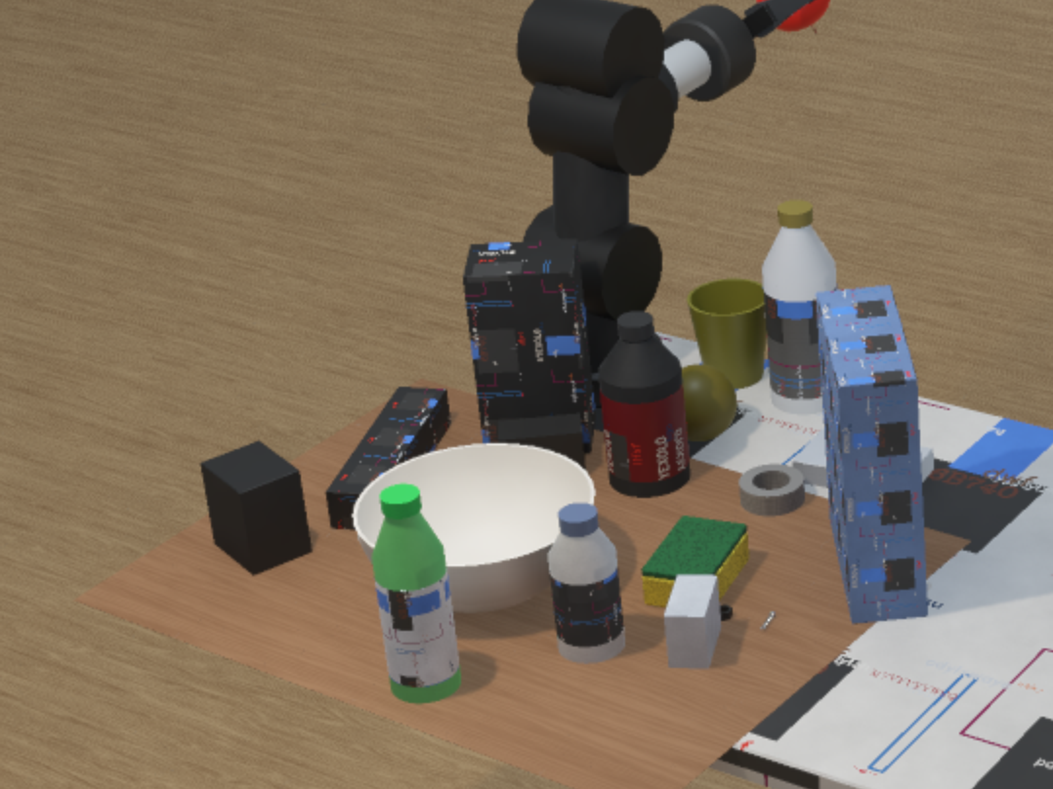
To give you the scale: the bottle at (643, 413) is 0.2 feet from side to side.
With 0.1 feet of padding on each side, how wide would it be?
0.4 feet
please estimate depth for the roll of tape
Approx. 7.5 feet
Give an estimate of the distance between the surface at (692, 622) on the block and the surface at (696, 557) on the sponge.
Approx. 0.3 feet
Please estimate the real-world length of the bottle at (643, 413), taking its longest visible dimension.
Approx. 0.5 feet
